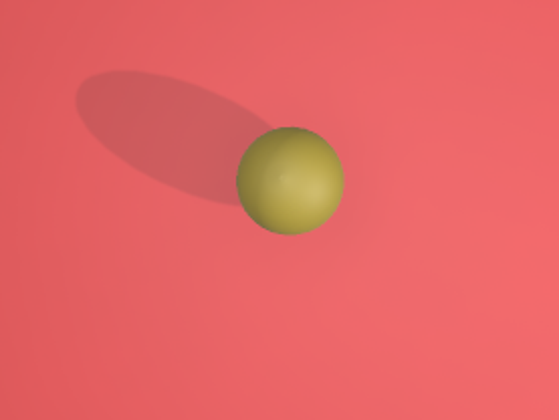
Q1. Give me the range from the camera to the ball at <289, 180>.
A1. ~393 mm

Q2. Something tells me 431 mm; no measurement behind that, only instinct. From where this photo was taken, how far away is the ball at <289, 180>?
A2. ~393 mm

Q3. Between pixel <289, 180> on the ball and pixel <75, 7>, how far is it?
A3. ~179 mm

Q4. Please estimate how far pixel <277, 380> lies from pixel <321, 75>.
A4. ~173 mm

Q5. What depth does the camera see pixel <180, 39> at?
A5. ~461 mm

